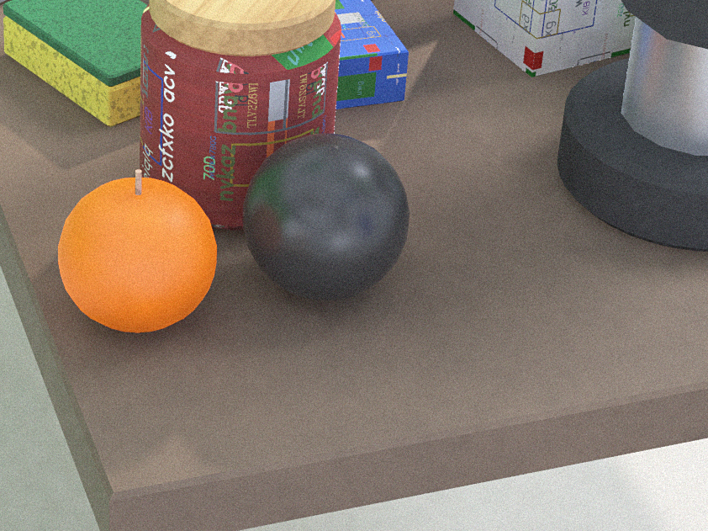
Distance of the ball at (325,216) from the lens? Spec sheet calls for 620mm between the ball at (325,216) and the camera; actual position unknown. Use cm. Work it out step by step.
Actual size ≈ 6.6 cm
Edge pixels: (266, 157), (385, 276)
Size in pixels = √((385 - 266)² + (276 - 157)²) = 168 px
Focal length ≈ 2050 px
Distance from the camera = focal length × actual size / size in pixels = 2050 × 6.6 / 168 = 80.5 cm
